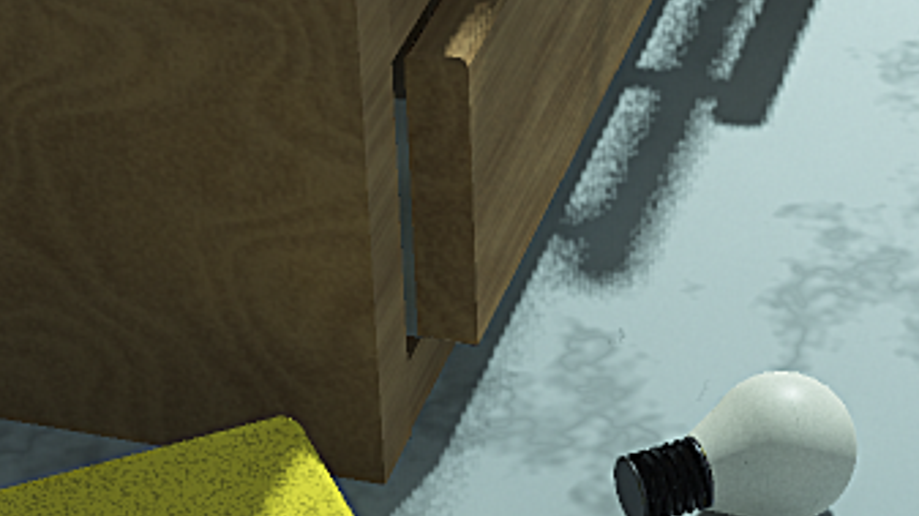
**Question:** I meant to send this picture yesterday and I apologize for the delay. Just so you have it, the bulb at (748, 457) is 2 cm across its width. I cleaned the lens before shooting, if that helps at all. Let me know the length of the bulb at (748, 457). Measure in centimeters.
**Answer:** 3 cm

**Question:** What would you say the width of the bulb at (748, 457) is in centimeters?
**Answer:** 2 cm

